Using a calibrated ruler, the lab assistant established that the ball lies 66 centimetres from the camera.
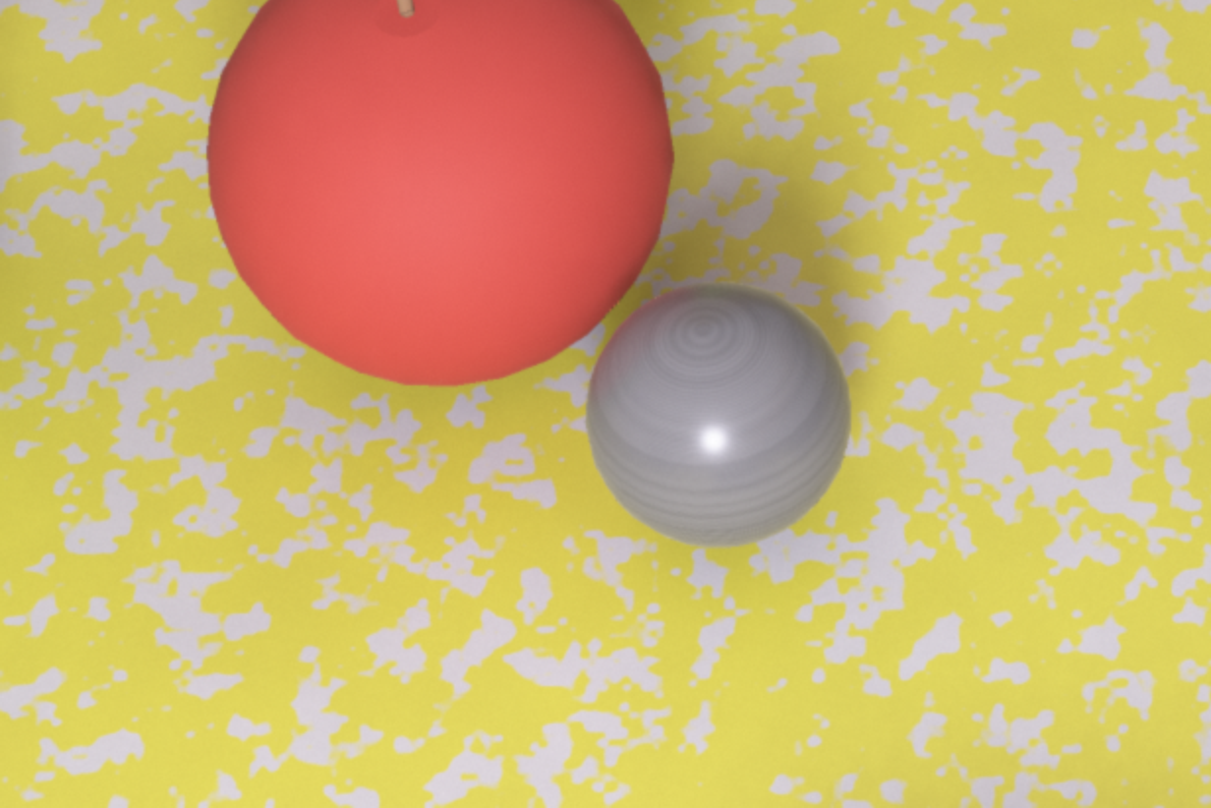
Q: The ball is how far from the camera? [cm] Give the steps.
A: Depth ≈ 66.0 cm, as given
No estimate is needed, so the answer is 66.0 cm.
